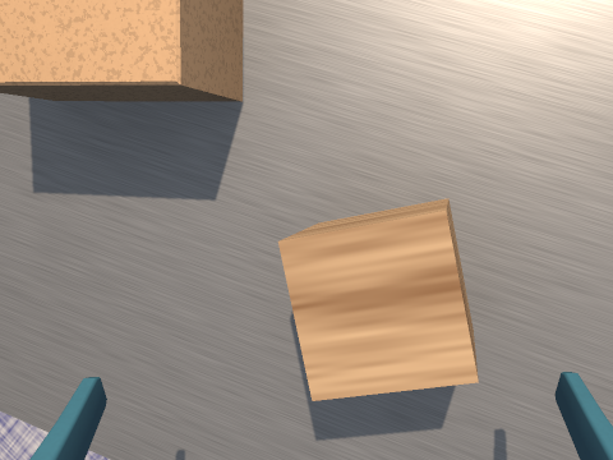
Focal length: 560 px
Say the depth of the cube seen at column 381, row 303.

Roughly 13.6 cm from the viewpoint.

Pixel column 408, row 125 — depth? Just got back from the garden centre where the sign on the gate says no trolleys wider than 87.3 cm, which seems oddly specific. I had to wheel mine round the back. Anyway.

Maybe 17 cm.

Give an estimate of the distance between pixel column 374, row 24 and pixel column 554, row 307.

roughly 10.2 cm

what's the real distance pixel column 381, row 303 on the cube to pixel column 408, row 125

About 6.2 cm apart.

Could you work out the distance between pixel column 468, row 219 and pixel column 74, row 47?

12 cm

